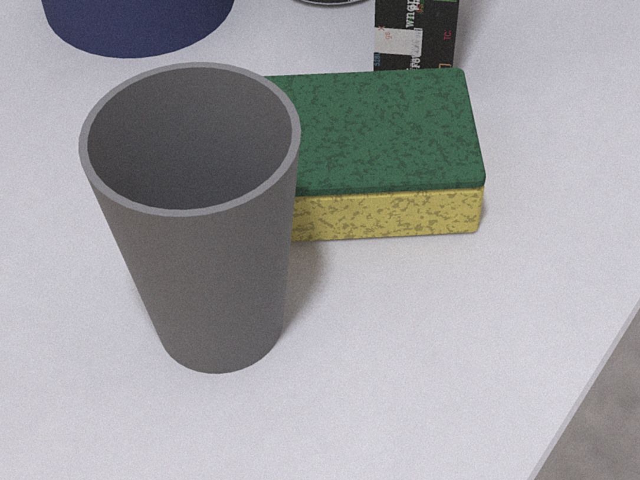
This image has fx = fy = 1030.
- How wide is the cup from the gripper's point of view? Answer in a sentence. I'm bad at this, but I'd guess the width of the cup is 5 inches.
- Measured across, the cup comes to 3 inches.
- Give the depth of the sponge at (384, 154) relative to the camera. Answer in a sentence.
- The distance from the camera to the sponge at (384, 154) is 18 inches.
